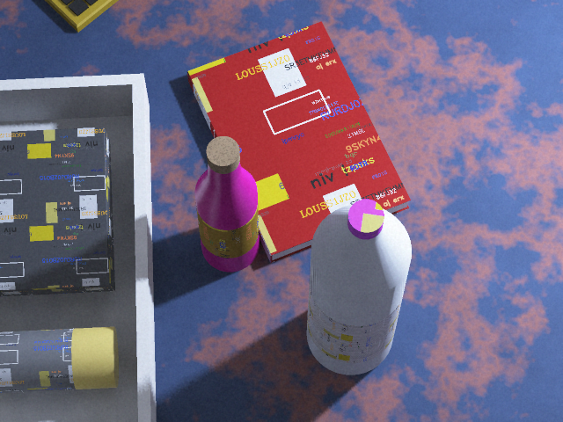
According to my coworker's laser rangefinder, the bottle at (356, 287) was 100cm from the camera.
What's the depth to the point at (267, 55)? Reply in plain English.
The depth is 126cm.
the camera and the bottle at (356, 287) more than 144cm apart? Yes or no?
no
